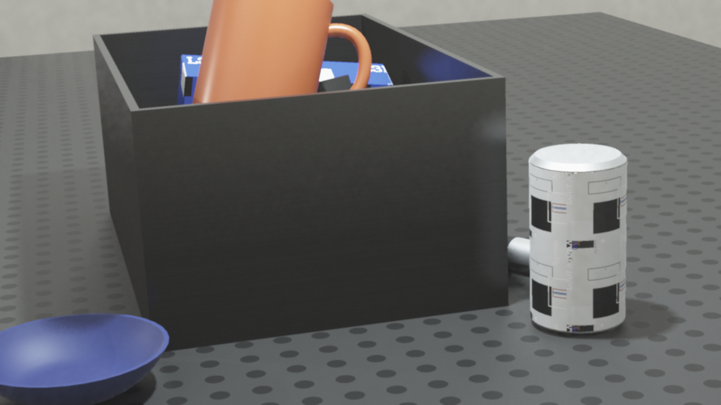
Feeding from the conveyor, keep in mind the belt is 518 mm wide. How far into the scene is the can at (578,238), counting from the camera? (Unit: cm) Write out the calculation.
Real size: about 6.5 cm
Edge pixels: (529, 240), (626, 240)
Size in pixels = 626 - 529 = 97 px
Focal length: about 1340 px
Depth = focal length * real size / size in pixels = 1340 * 6.5 / 97 = 89.8 cm
